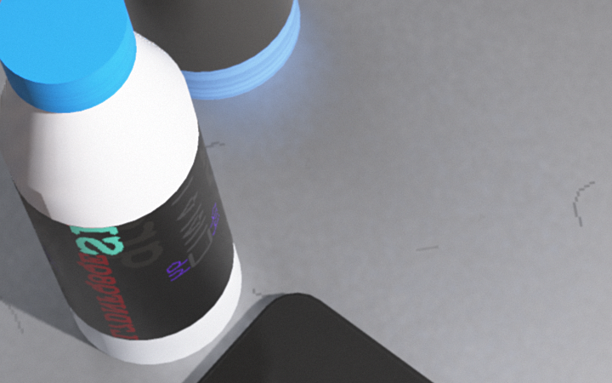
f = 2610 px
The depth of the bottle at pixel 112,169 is 23.2 inches.
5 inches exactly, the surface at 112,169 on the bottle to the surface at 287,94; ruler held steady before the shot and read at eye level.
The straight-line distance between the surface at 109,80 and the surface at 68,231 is 2.2 inches.
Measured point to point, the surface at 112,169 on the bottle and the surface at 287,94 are 5 inches apart.
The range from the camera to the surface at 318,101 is 27.8 inches.
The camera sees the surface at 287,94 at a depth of 27.9 inches.
